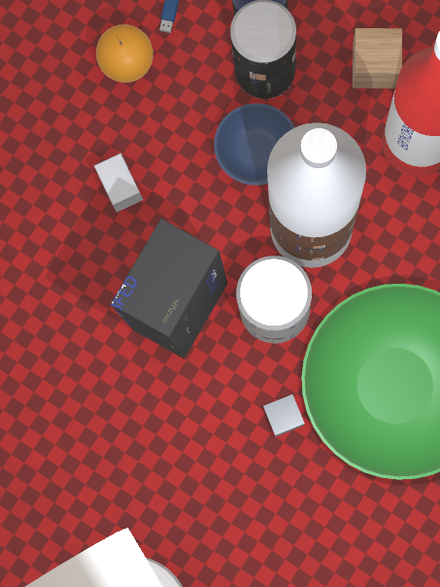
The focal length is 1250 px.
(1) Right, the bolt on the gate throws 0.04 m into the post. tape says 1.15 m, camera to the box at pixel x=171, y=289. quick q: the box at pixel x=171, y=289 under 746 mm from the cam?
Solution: no
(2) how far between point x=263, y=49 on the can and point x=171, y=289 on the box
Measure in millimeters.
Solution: about 271 mm
